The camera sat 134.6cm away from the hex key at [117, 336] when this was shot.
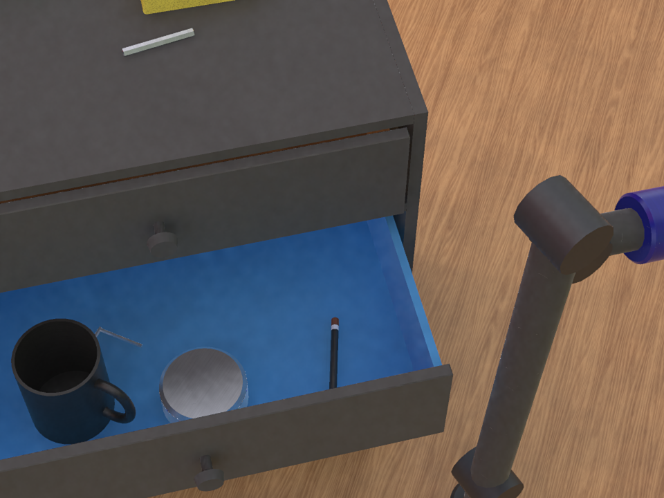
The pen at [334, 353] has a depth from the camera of 133.2cm.
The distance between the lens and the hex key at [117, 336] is 134.6cm.
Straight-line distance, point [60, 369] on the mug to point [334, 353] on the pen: 27.1cm.
